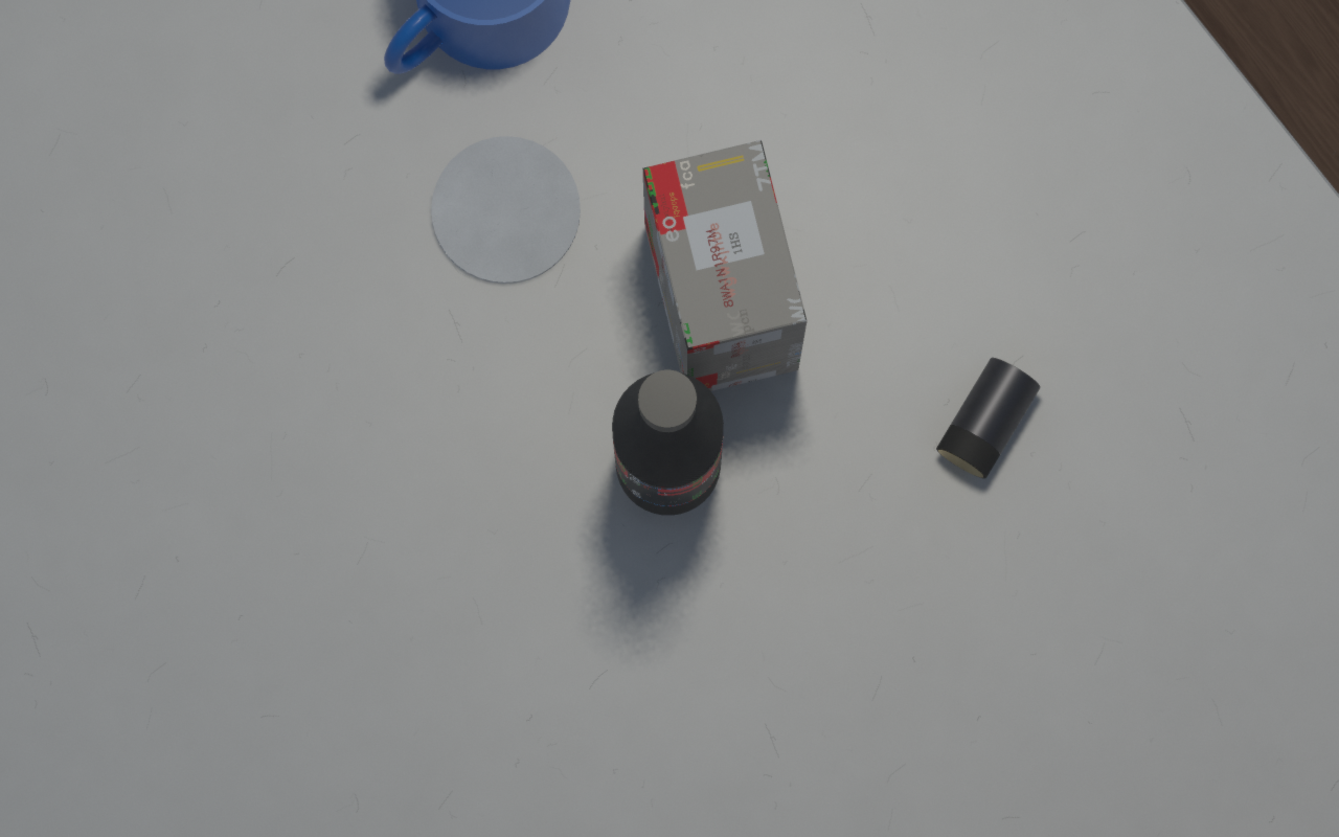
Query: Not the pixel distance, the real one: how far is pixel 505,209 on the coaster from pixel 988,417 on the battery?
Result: 1 foot
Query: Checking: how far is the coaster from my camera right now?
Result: 7.8 feet
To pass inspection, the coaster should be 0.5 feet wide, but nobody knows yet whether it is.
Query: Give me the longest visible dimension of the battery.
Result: 0.2 feet
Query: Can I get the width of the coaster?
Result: 0.3 feet
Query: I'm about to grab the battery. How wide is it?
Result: 0.1 feet
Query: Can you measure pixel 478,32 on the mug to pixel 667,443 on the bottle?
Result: 0.9 feet
